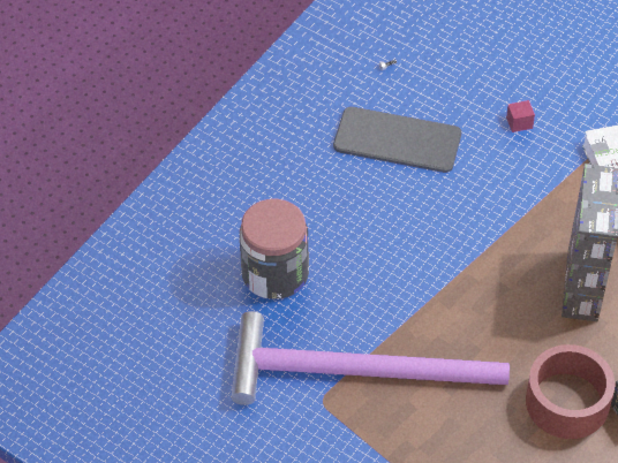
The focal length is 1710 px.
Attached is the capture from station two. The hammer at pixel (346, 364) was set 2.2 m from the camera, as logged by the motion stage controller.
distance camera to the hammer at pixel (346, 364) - 2.2 m
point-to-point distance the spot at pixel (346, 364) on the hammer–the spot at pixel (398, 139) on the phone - 0.4 m
